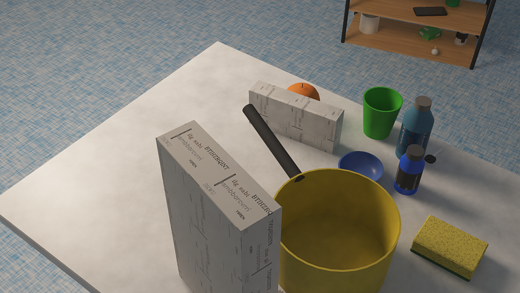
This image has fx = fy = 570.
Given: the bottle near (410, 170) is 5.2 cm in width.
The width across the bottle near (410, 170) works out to 5.2 cm.
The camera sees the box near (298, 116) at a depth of 133.1 cm.
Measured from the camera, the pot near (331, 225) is 119.8 cm away.
